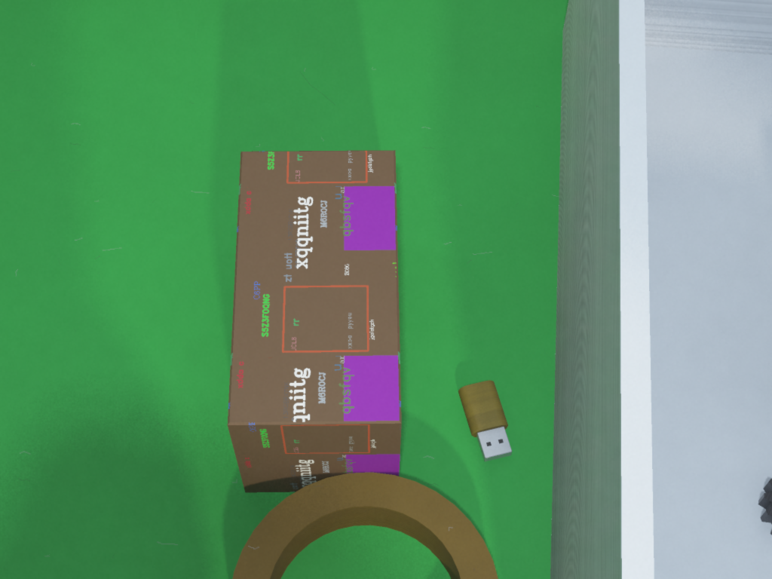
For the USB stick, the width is 1.6 centimeters.
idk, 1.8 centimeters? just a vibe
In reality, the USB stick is 1.6 centimeters wide.
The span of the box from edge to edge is 6.4 centimeters.
